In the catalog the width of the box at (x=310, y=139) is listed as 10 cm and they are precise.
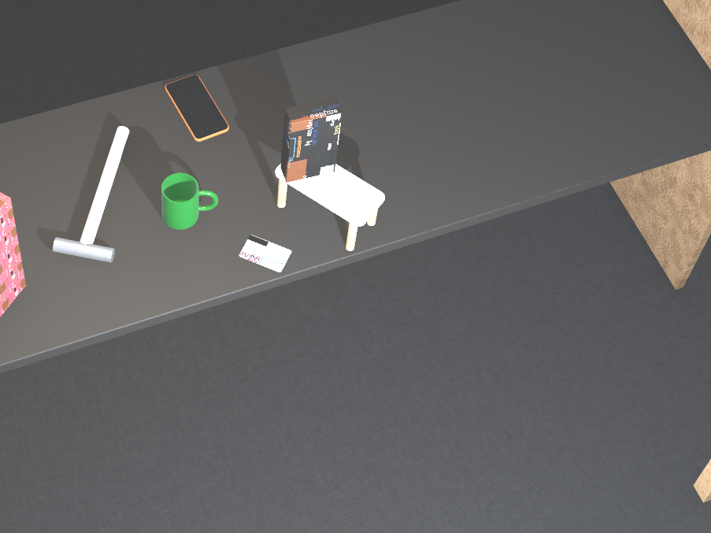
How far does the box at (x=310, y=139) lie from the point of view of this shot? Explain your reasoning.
Physical span ≈ 10.0 cm, as given
Opposite edges: (282, 137), (337, 142)
Span in the image = √((337 - 282)² + (142 - 137)²) = 55 px
Focal length ≈ 1520 px
Distance from the camera = focal length · physical span / span in the image = 1520 · 10.0 / 55 = 276.4 cm
